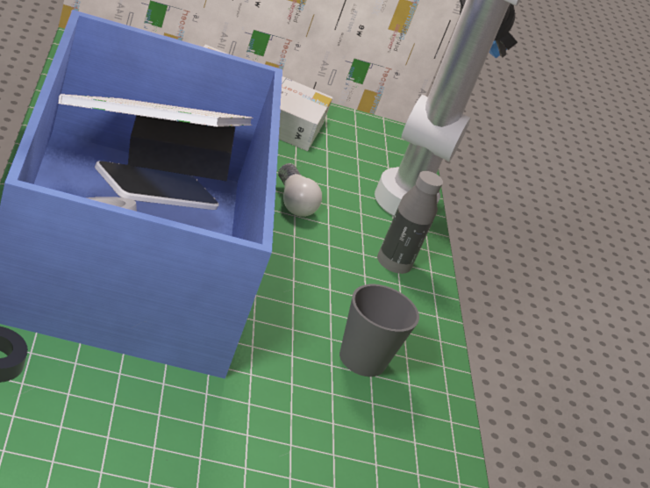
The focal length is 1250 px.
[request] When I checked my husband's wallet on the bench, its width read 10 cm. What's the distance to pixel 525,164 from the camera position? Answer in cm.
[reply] Maybe 367 cm.
